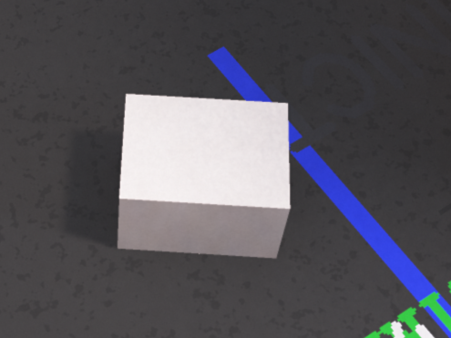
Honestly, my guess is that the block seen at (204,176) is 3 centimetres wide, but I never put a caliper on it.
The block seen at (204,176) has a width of 4 centimetres.
